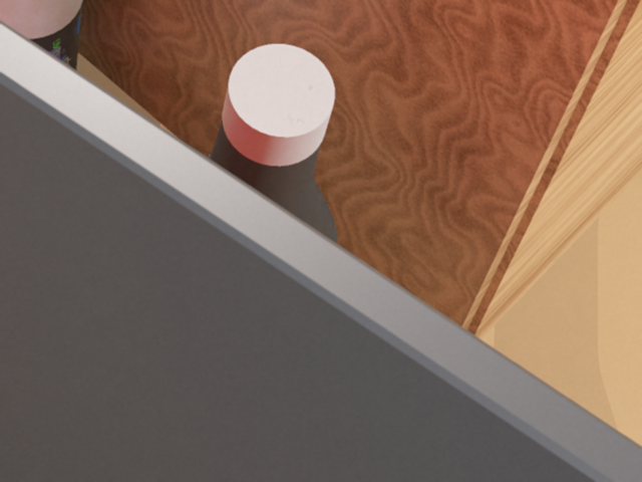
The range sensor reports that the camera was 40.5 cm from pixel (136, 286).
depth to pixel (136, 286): 40.5 cm
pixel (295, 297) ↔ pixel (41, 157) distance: 5.1 cm
